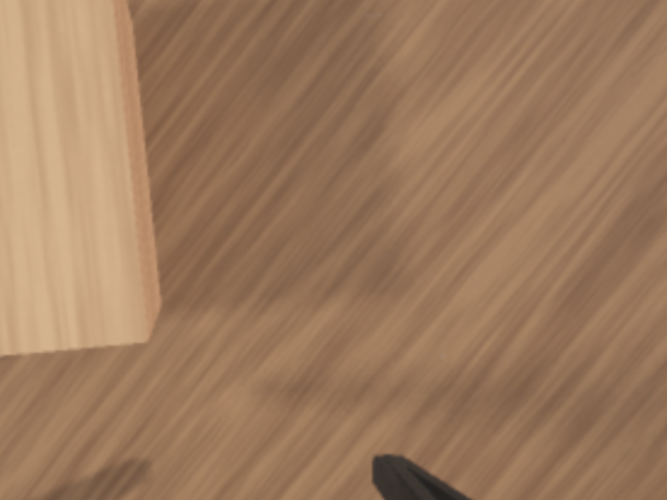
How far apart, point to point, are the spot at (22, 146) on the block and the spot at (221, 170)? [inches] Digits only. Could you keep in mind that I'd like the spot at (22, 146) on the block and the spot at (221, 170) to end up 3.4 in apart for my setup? 2.8
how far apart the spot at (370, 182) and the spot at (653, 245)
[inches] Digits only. 2.9
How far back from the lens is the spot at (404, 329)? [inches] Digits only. 7.9
